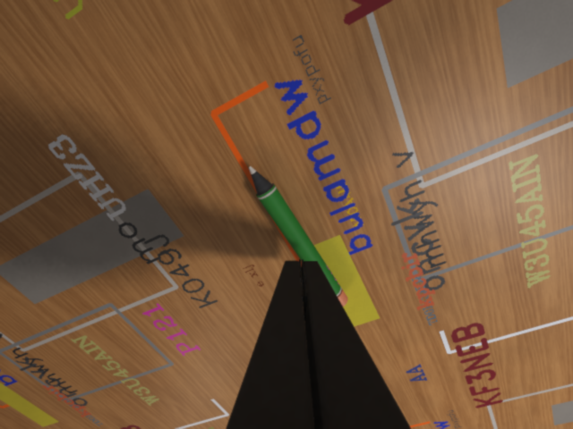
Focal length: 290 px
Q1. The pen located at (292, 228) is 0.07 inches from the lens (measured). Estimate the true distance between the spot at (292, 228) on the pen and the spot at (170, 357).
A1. 5.4 inches

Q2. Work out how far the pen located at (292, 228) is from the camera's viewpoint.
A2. That 0.07 inches doesn't fit this picture. I'd estimate 5.4 inches.

